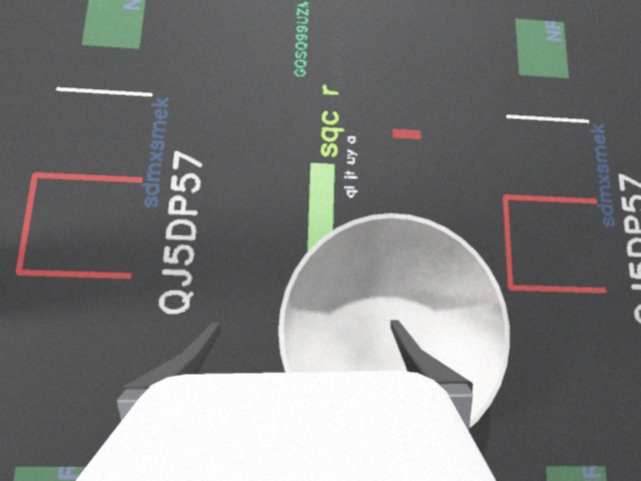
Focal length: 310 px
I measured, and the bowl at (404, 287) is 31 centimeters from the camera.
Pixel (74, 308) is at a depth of 29.4 centimeters.
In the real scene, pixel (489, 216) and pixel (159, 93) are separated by 37.8 centimeters, point to point.
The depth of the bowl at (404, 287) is 31 centimeters.
